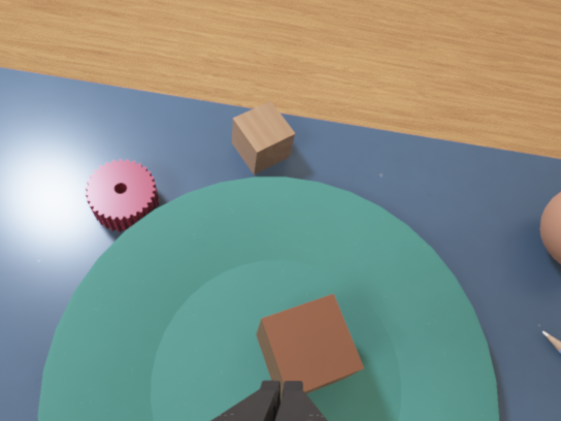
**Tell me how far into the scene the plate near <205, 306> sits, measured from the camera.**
31cm

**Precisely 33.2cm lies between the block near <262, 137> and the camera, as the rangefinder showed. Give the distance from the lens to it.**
33.2cm

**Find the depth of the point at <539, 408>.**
30.6cm

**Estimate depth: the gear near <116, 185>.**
31.6cm

